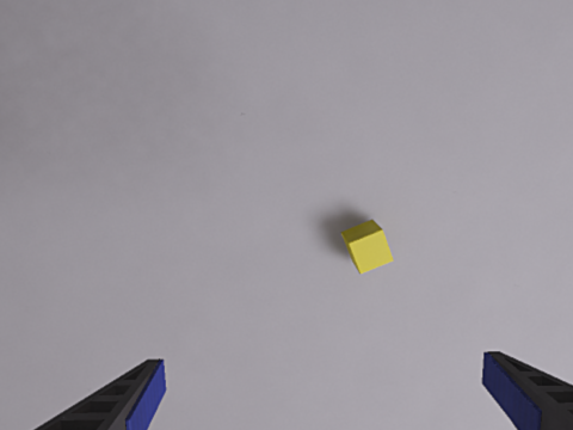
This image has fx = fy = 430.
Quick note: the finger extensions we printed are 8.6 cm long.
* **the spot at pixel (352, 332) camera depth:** 29.6 cm.
